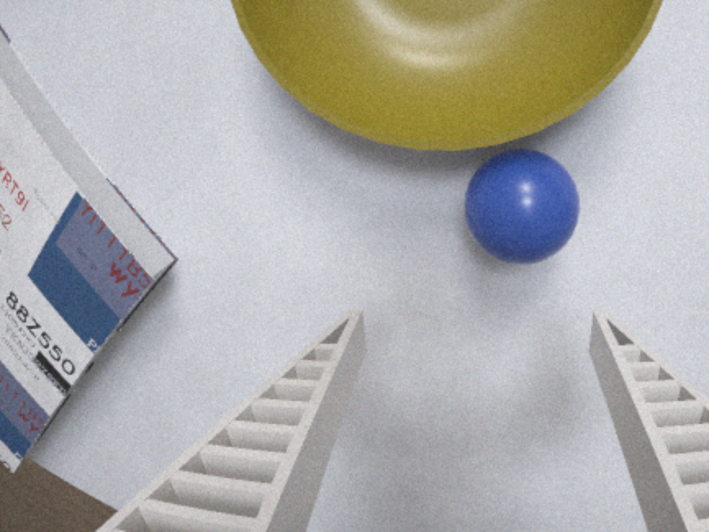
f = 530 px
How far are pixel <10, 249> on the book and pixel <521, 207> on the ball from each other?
25.1 cm

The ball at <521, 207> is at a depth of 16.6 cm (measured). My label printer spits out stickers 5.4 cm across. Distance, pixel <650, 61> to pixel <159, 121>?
21.1 cm

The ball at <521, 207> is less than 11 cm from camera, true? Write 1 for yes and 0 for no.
0

